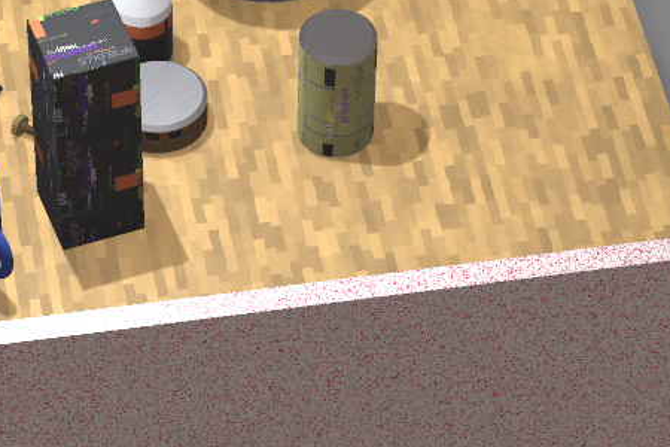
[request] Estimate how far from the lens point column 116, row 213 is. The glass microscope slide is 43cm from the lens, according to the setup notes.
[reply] 284cm.
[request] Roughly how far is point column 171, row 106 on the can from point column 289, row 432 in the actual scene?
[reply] 54cm.
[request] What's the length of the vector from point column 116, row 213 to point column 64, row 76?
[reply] 18cm.
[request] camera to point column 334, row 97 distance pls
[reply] 286cm.
